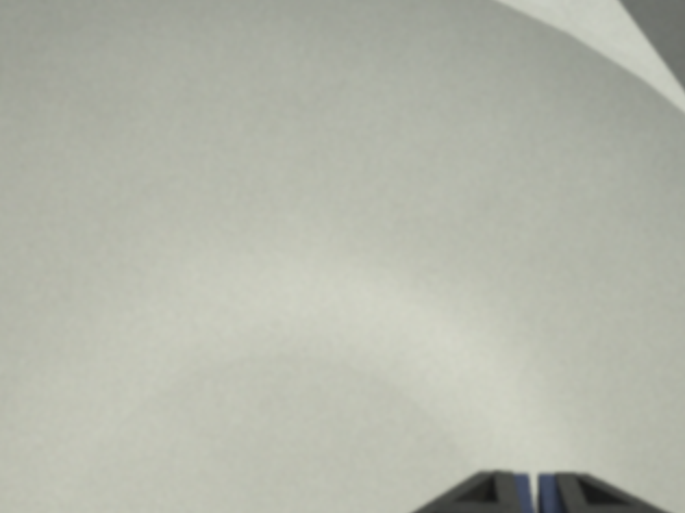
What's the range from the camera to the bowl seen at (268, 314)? 0.173 m
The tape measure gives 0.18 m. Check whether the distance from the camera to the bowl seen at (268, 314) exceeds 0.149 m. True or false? true
